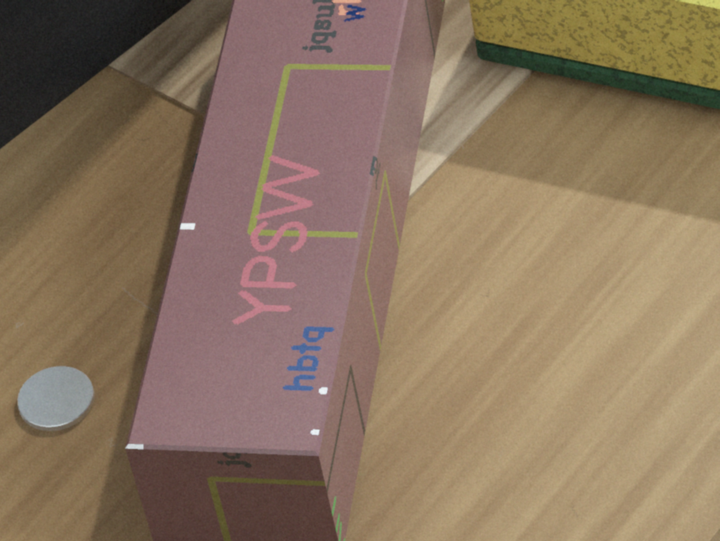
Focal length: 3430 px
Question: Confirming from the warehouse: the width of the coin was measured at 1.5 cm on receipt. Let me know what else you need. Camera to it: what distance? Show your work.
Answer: Physical span ≈ 1.5 cm (your figure)
Edge pixels: (19, 410), (92, 386)
Span in pixels = sqrt((92 - 19)^2 + (410 - 386)^2) = 77 px
Distance = focal length * physical span / span in pixels = 3430 * 1.5 / 77 = 66.8 cm
